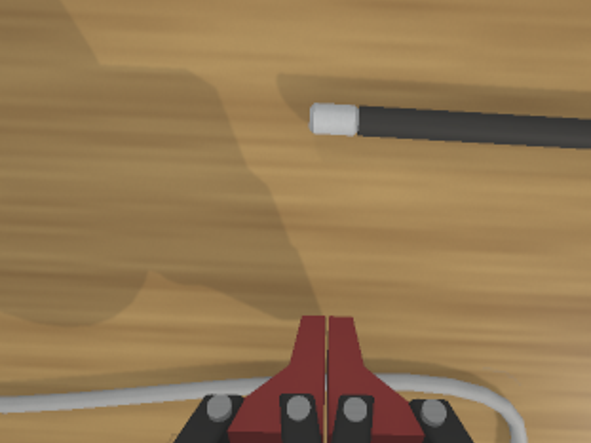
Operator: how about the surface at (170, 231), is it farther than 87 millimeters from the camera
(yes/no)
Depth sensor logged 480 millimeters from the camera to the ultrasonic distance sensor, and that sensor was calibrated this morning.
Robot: yes
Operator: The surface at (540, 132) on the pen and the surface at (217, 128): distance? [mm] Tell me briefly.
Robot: Close to 75 millimeters.
